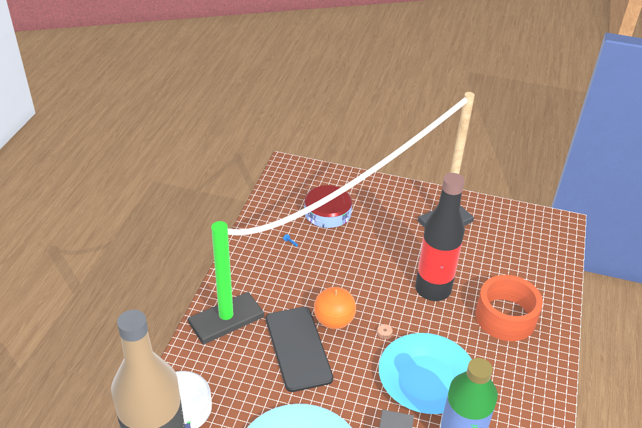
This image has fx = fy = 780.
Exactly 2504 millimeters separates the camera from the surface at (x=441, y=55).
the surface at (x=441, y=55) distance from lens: 2504 millimeters
